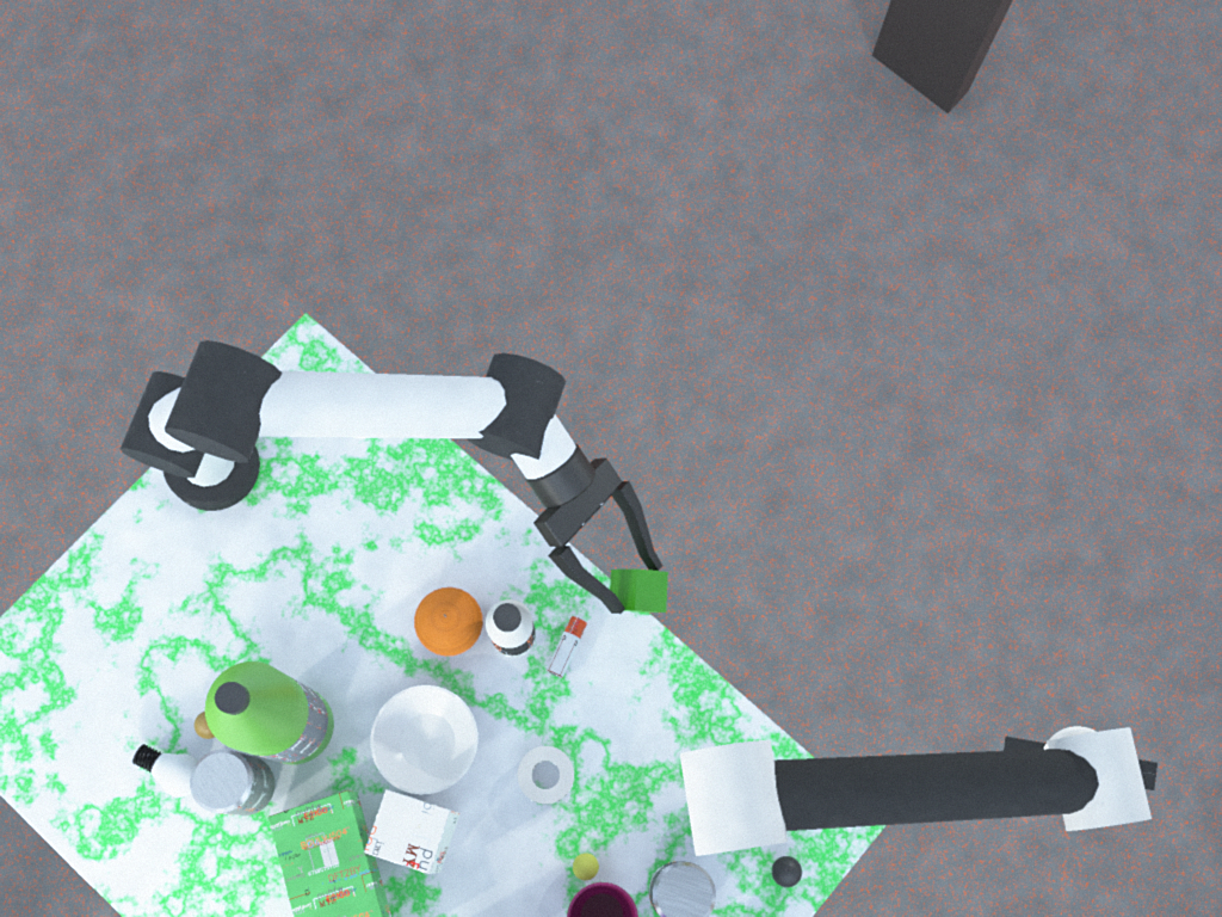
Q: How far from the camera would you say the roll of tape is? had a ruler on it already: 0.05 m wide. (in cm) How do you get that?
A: Actual size = 5.0 cm, as given
Edges: (518, 775), (573, 775)
Size in pixels = 573 - 518 = 55 px
Focal length ≈ 1470 px
Depth = focal length · actual size / size in pixels = 1470 · 5.0 / 55 = 133.6 cm
